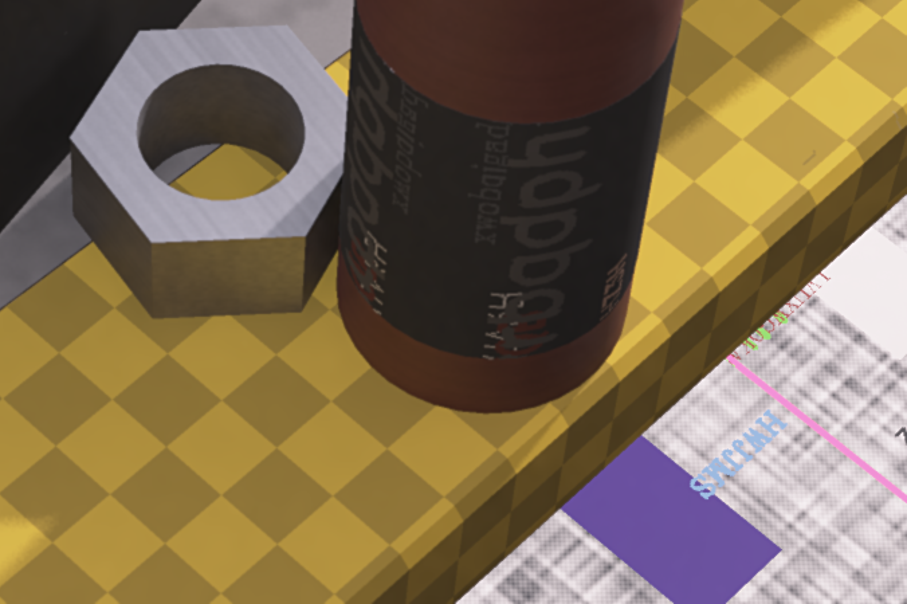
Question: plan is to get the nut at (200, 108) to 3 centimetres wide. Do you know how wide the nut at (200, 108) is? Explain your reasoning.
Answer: Distance ≈ 54.4 cm
Edges: (71, 177), (342, 167)
Size in pixels = sqrt((342 - 71)^2 + (177 - 167)^2) = 271 px
Focal length ≈ 3700 px
True size = distance * size in pixels / focal length = 54.4 * 271 / 3700 = 4.0 cm
